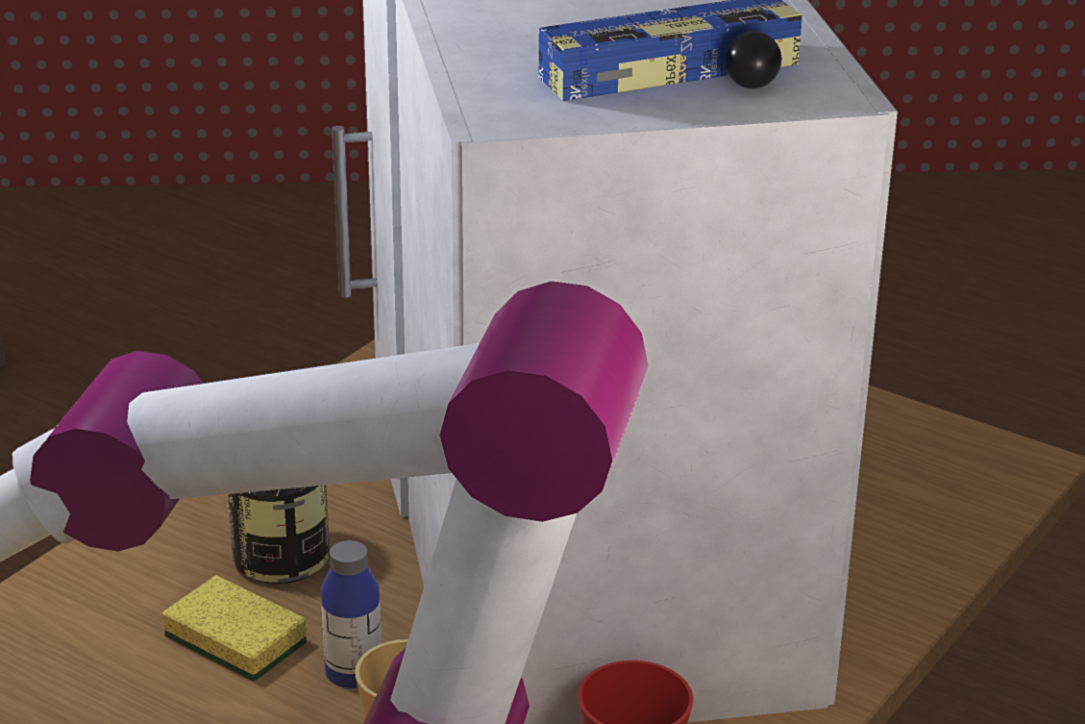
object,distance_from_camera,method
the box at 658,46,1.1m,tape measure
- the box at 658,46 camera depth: 1.1m
